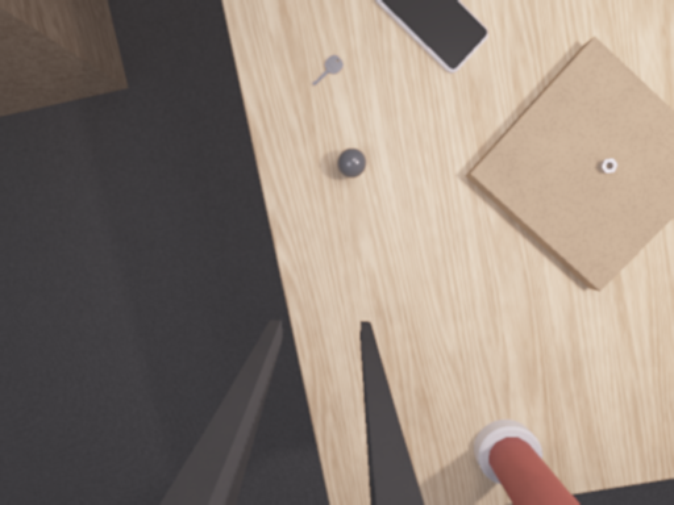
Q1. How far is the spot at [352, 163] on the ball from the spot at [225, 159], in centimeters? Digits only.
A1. 108.9

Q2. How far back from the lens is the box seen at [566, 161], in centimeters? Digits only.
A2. 42.4

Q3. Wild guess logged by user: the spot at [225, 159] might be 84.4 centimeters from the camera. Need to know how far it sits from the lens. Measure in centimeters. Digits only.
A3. 135.1

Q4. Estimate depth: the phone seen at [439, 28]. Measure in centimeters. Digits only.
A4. 42.7

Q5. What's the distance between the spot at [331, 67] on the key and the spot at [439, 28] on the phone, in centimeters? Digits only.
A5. 15

